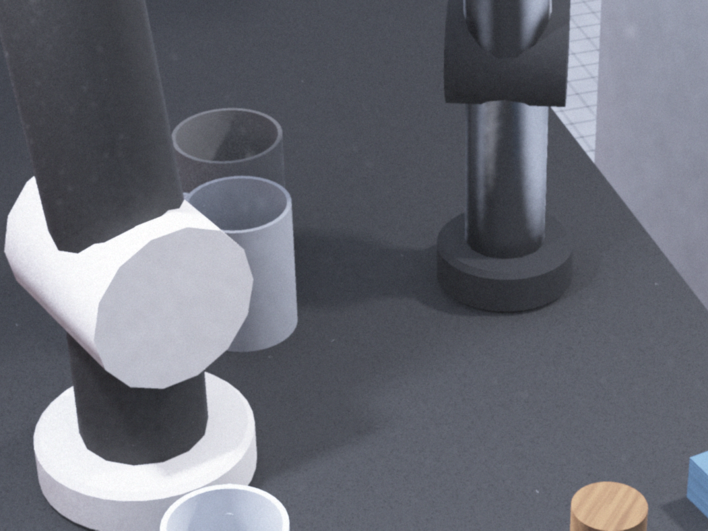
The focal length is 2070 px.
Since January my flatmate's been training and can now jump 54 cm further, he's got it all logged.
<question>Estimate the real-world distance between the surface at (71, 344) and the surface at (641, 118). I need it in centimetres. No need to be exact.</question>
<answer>About 120 cm</answer>
